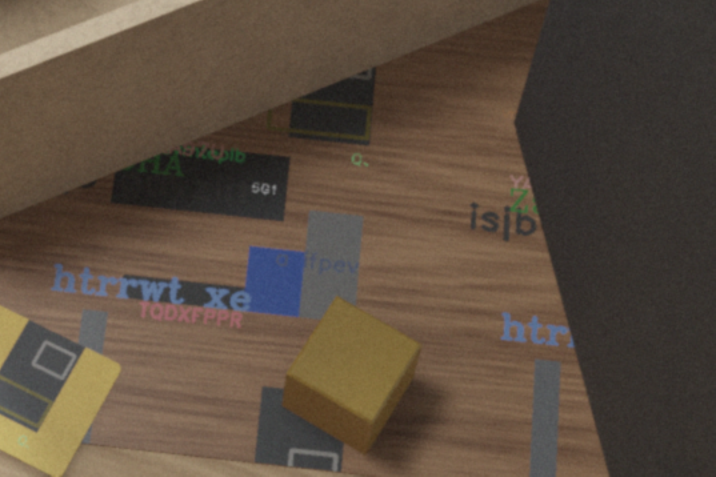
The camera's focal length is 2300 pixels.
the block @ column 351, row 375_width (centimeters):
4.3
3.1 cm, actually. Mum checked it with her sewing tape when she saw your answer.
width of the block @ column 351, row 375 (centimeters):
3.1
